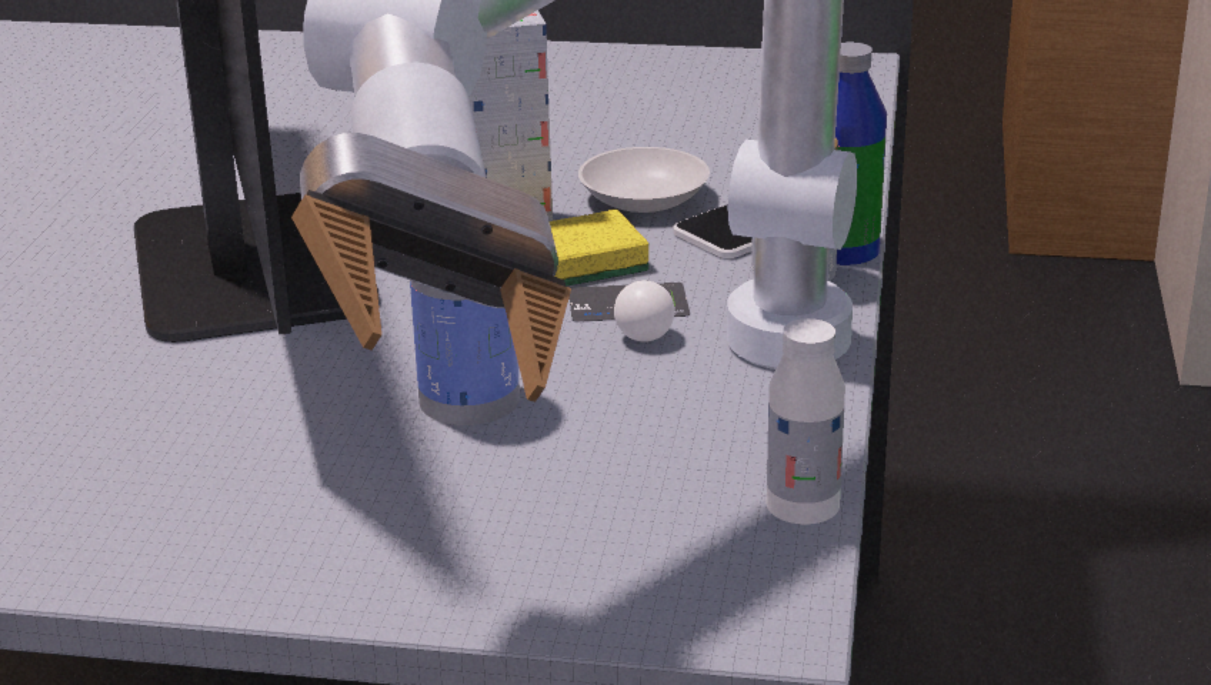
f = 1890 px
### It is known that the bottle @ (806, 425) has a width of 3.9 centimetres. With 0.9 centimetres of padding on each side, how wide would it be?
5.7 centimetres

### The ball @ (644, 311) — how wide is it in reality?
3.6 centimetres

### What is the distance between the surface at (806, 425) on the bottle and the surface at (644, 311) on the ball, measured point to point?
21.2 centimetres

